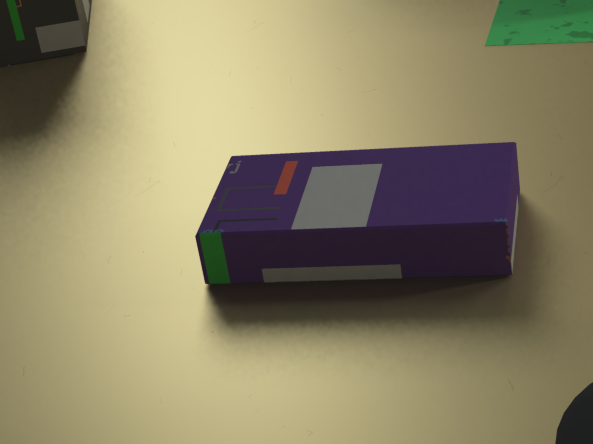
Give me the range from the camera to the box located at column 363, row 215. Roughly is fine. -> 48 cm.
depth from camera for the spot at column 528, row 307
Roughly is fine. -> 46 cm.
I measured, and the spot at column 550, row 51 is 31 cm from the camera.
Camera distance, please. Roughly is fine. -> 31 cm.
